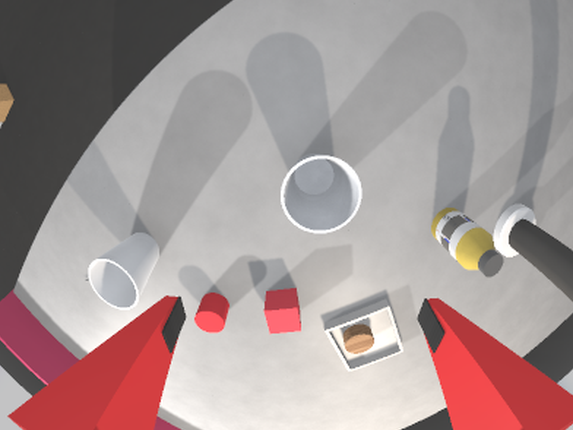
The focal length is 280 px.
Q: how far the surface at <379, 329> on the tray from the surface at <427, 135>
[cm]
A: Around 31.8 centimetres
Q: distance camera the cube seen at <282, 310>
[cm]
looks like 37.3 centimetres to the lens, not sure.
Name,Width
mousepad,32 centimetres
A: Around 35.5 centimetres
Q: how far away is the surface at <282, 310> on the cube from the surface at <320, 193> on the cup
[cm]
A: Around 16.1 centimetres
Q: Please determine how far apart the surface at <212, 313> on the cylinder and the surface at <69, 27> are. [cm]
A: Around 138.5 centimetres
